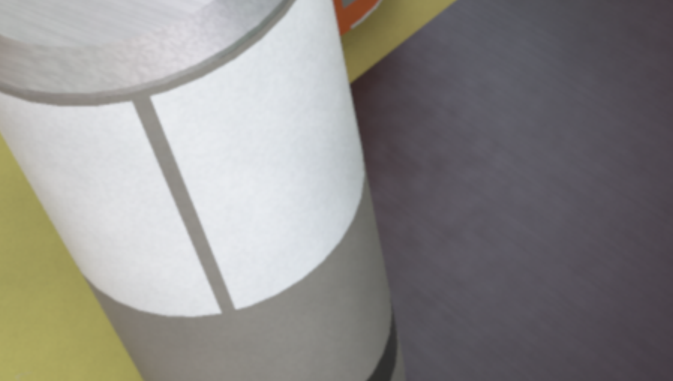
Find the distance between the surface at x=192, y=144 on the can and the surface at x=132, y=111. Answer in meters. 0.01
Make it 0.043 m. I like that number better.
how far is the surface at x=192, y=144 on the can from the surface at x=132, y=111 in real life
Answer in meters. 0.01
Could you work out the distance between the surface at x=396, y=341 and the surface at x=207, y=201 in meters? 0.086
